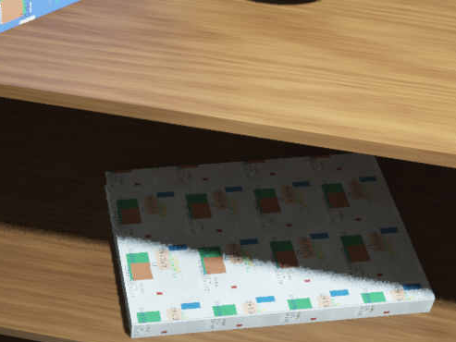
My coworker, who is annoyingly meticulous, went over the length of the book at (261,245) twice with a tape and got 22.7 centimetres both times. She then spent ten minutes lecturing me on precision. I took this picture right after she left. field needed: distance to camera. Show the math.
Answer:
Physical span = 22.7 cm (given)
Edges: (116, 255), (405, 229)
Apparent span = sqrt((405 - 116)^2 + (255 - 229)^2) = 290 px
Focal length: about 1020 px
Distance = focal length * physical span / apparent span = 1020 * 22.7 / 290 = 79.8 cm
